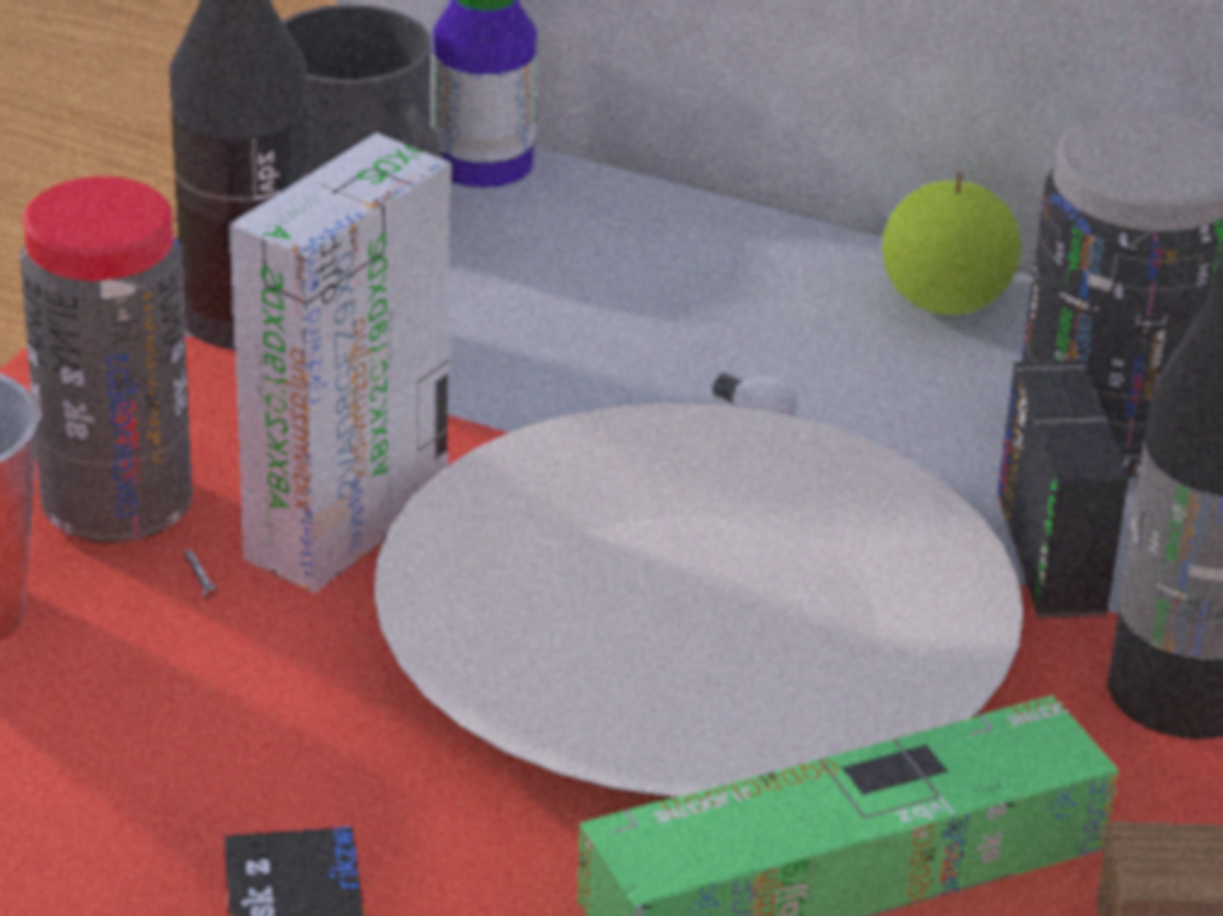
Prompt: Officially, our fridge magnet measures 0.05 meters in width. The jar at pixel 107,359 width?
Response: Roughly 0.06 meters.

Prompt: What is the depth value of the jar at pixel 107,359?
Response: The depth is 1.32 meters.

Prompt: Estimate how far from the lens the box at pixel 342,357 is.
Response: Looks like 1.31 meters.

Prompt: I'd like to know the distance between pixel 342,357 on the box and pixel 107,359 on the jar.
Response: That's roughly 0.09 meters.

